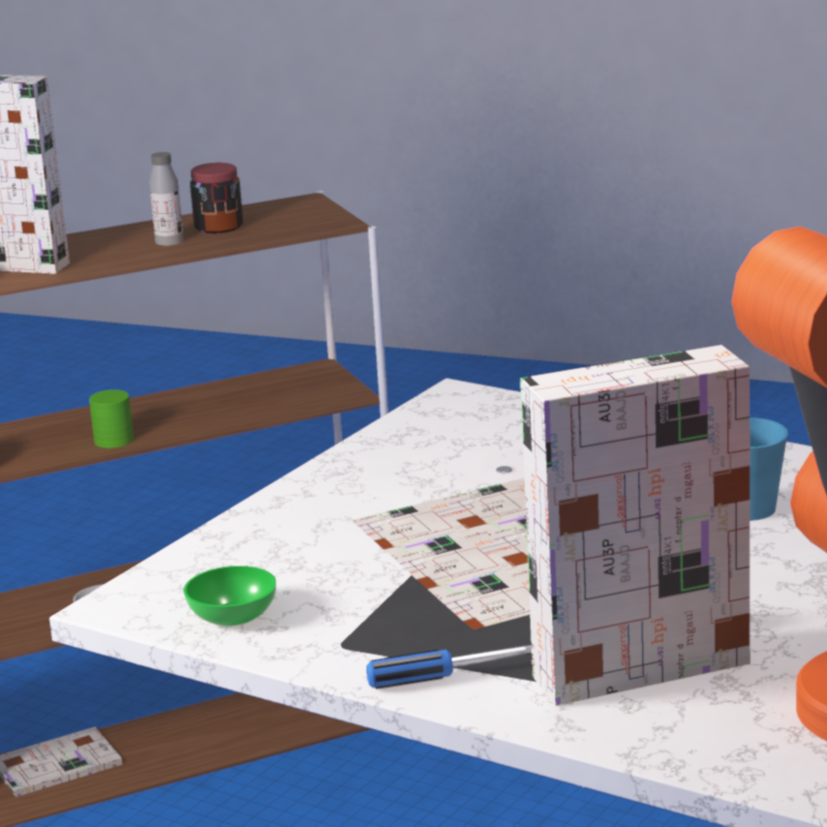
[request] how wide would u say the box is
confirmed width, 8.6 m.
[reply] About 0.2 m, going by the photo. Is 8.6 m a typo?
